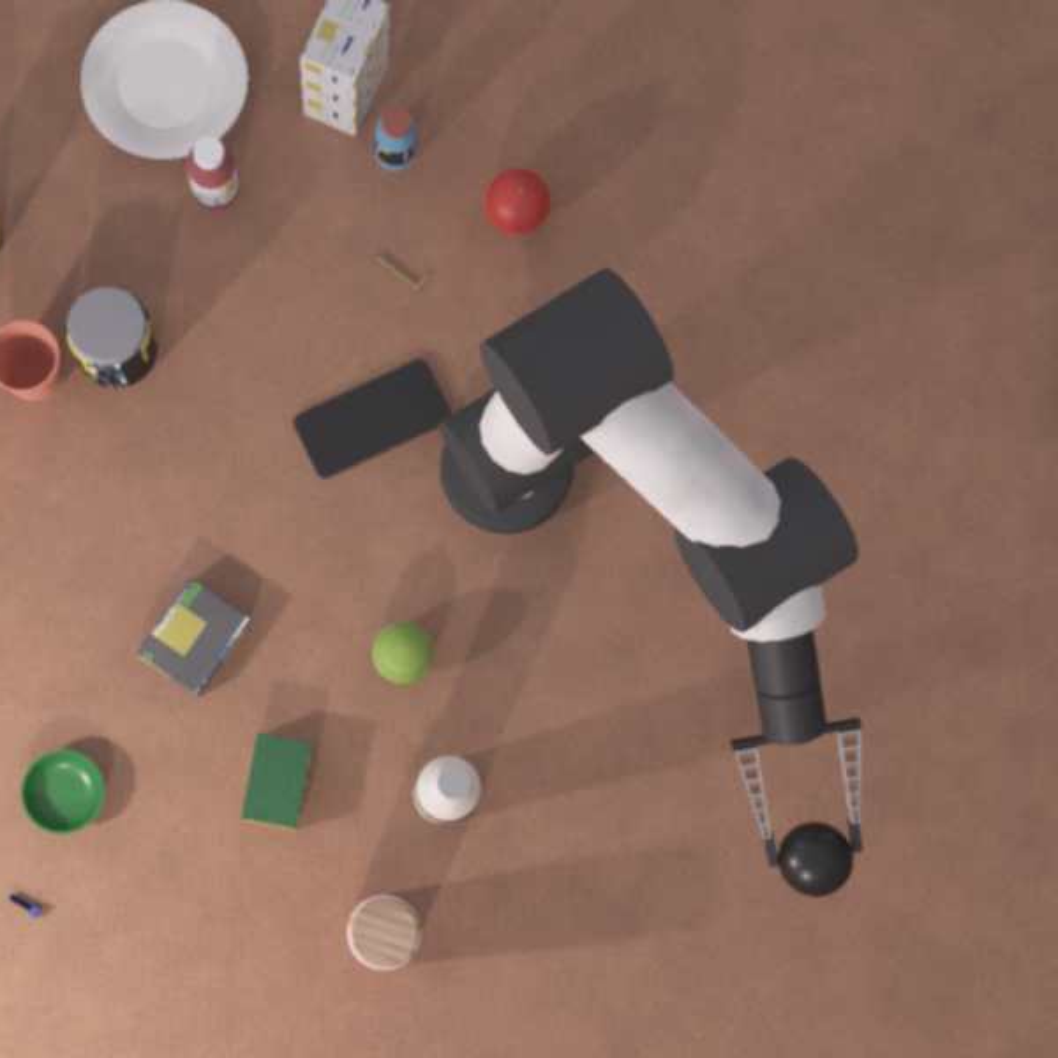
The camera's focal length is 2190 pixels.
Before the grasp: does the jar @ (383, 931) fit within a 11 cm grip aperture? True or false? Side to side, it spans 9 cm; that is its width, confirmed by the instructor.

true

